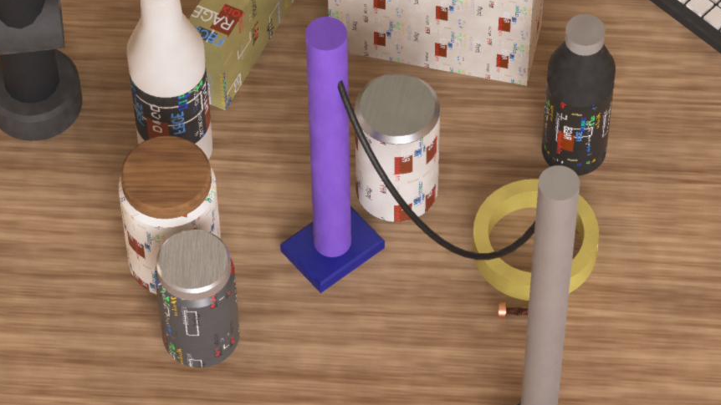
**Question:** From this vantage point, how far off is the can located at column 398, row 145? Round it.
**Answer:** around 2.3 m

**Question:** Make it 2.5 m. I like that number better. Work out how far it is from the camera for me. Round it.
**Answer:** around 2.3 m

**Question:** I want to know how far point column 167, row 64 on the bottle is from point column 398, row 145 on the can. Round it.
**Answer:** around 0.2 m

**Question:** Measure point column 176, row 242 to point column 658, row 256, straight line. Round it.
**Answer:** around 0.4 m

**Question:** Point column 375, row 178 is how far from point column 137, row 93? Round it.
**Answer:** around 0.2 m

